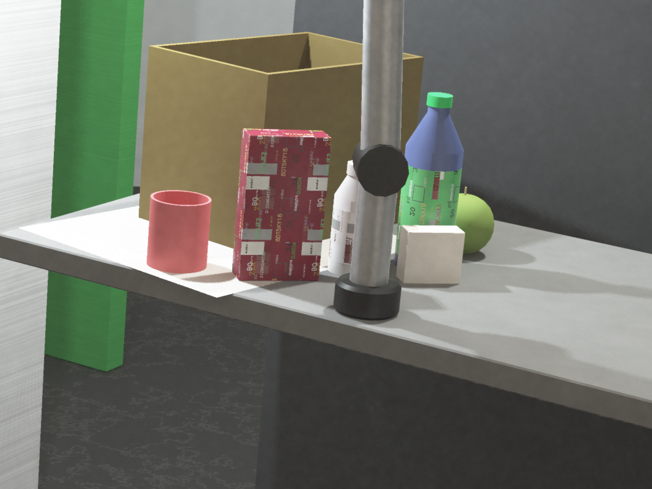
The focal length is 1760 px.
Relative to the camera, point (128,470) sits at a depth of 3.2 m.
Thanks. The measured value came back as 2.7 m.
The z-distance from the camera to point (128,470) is 2.7 m.
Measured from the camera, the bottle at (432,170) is 1.7 m away.
